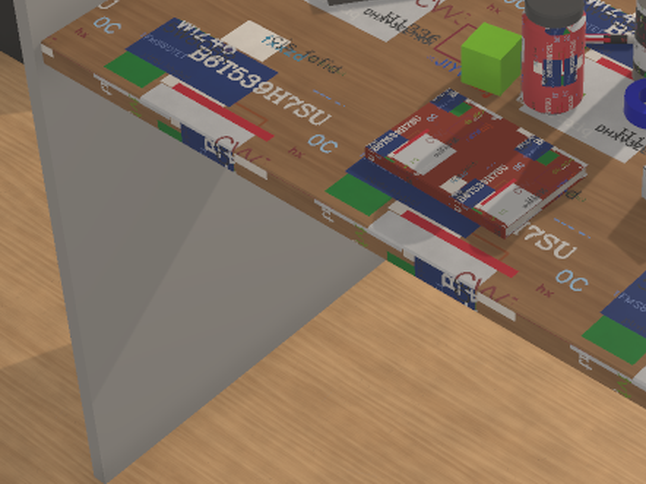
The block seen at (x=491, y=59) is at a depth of 2.07 metres.
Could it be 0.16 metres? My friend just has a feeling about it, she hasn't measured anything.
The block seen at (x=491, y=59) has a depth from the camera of 2.07 metres.
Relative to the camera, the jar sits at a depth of 2.01 metres.
